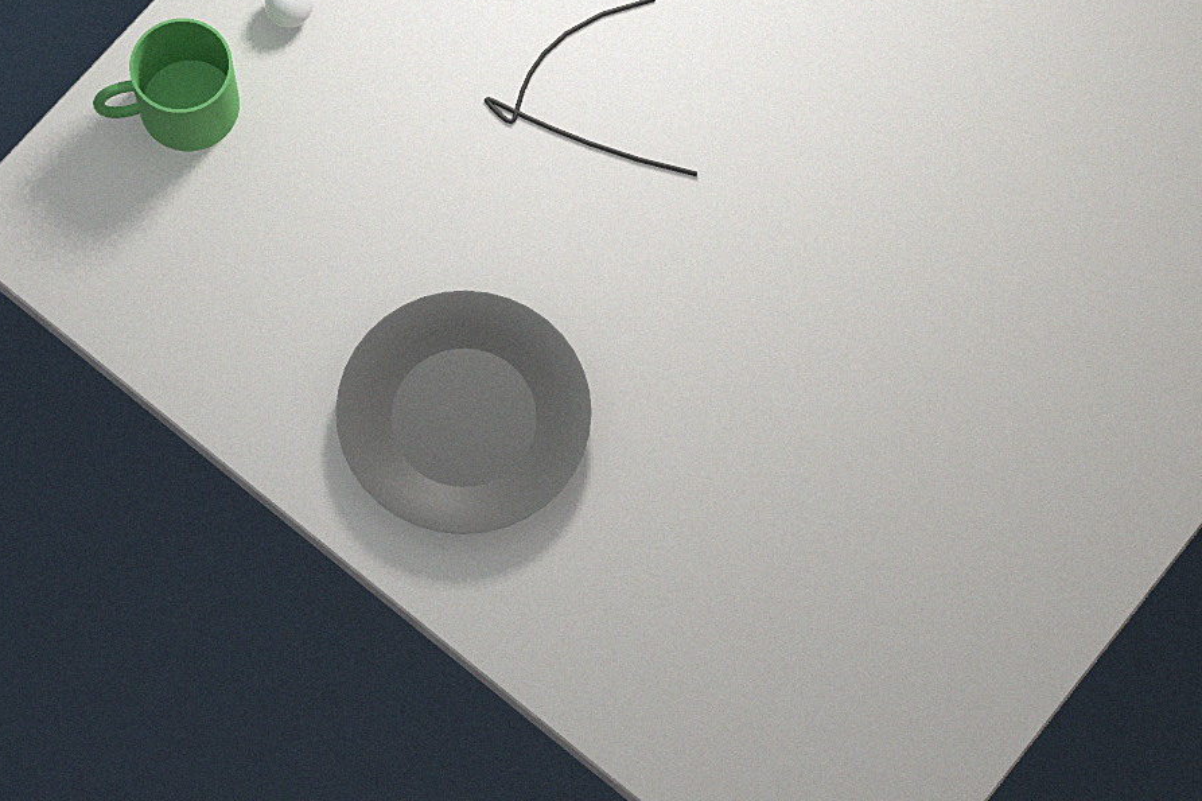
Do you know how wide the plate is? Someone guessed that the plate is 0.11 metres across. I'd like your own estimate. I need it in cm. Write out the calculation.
Depth ≈ 281.3 cm
Endpoints: (375, 499), (551, 324)
Size in pixels = √((551 − 375)² + (499 − 324)²) = 248 px
Focal length ≈ 3370 px
Real size = depth × size in pixels / focal length = 281.3 × 248 / 3370 = 20.7 cm
